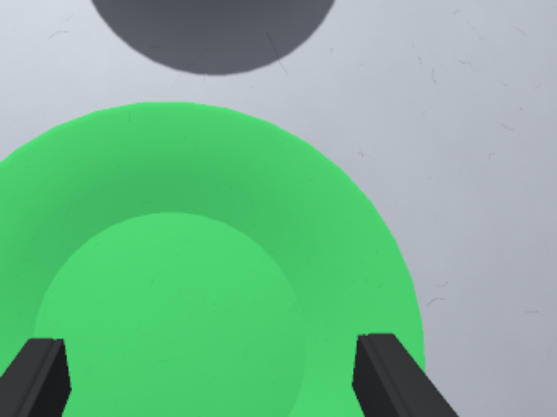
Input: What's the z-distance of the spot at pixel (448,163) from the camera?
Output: about 0.237 meters
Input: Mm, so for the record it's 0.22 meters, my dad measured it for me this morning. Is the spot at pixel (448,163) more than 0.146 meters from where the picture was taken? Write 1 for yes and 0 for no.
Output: 1
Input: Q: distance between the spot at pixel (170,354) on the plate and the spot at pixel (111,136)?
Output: about 0.089 meters
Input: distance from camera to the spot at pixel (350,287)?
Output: about 0.193 meters
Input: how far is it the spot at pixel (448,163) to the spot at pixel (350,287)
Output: about 0.072 meters
